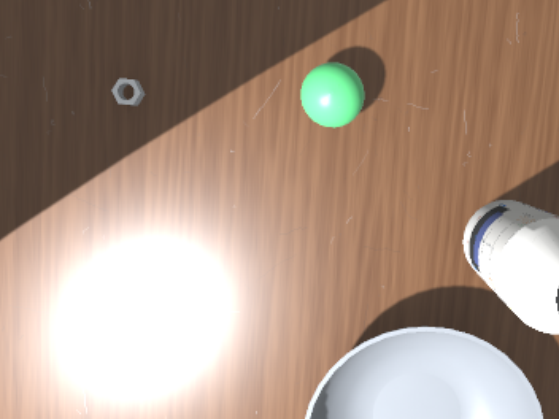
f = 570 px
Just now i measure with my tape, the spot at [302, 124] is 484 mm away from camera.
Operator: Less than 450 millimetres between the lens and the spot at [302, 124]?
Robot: No
